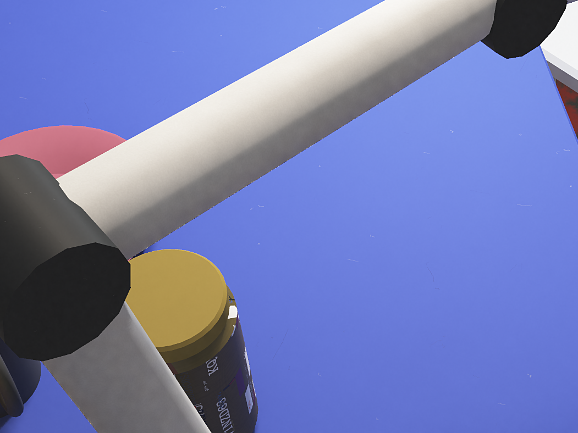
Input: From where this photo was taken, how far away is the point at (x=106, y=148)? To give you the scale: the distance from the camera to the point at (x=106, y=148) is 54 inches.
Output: 54 inches
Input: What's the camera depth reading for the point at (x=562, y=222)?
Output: ~50.3 inches
